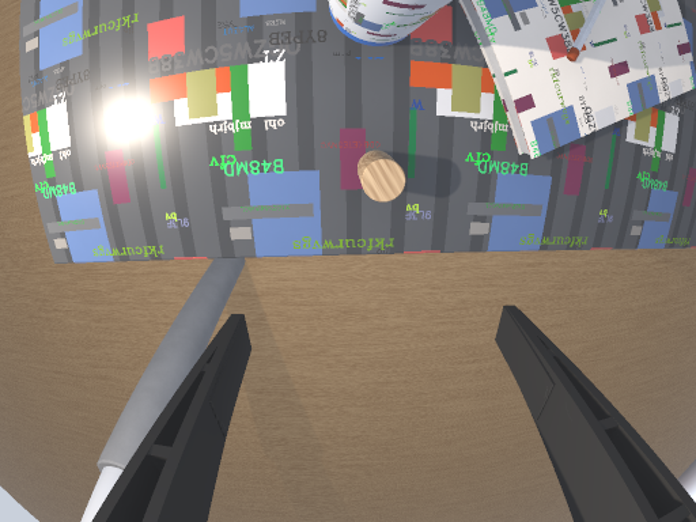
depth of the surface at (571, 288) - 115.5 cm
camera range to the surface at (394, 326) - 117.9 cm
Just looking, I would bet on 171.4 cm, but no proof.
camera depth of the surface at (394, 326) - 117.9 cm
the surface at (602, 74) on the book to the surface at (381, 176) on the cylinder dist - 18.7 cm
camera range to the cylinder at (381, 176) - 19.6 cm
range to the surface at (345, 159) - 22.8 cm
